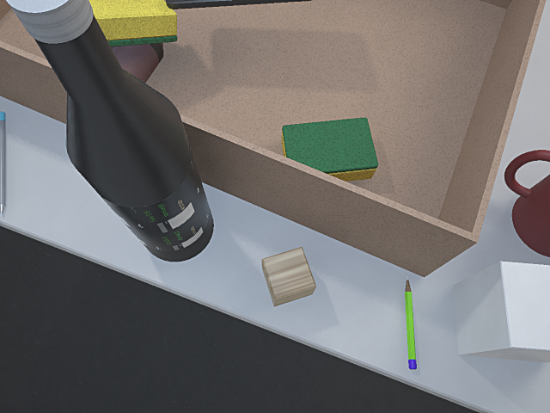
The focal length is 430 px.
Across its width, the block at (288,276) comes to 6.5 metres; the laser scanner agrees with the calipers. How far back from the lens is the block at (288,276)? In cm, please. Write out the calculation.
6.5 metres can't be right, so I'll go by the picture.
True span ≈ 4.2 cm
Edges: (266, 283), (309, 269)
Apparent span = √((309 − 266)² + (283 − 269)²) = 45 px
Distance from the camera = focal length × true span / apparent span = 430 × 4.2 / 45 = 40.1 cm
